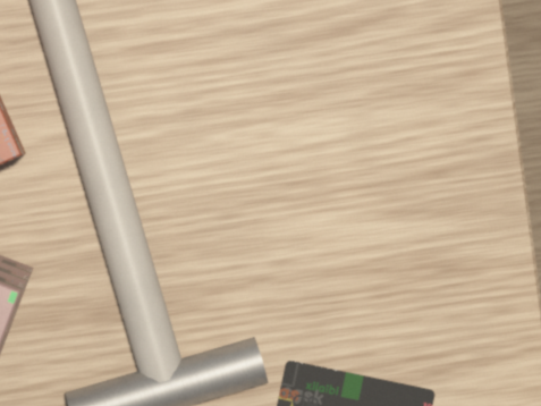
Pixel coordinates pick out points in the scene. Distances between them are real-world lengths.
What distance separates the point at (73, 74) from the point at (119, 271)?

0.11m

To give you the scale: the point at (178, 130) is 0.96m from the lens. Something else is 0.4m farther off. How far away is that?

1.36m

